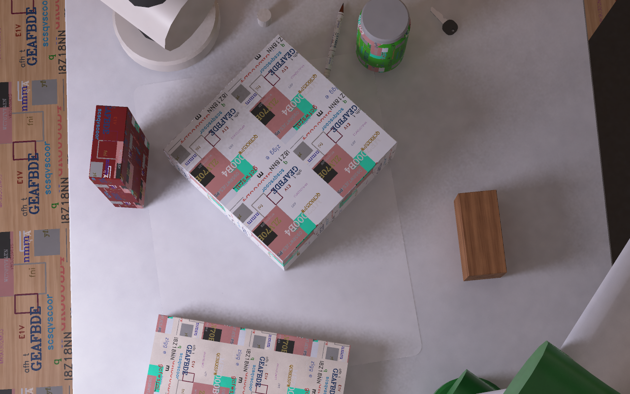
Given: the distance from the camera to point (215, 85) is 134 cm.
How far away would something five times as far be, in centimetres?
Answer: That would be 670 cm.
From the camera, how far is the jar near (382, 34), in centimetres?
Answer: That's 124 cm.
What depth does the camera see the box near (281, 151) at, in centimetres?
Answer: It's 125 cm away.
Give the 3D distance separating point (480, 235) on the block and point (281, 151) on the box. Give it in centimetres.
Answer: I get 23 cm.
